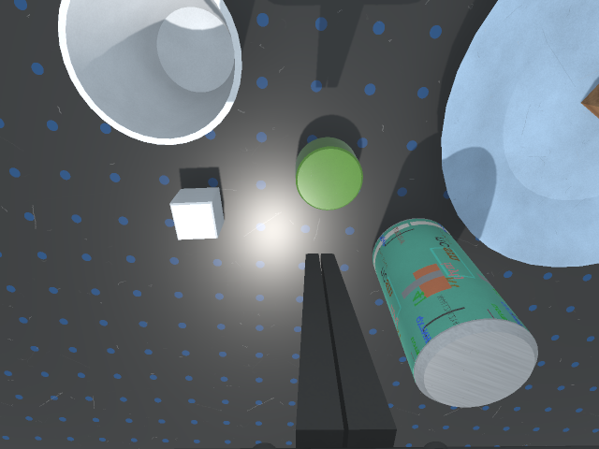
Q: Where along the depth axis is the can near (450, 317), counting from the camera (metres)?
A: approximately 0.184 m
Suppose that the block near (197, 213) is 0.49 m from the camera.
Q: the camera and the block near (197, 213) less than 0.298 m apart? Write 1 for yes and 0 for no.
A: 0
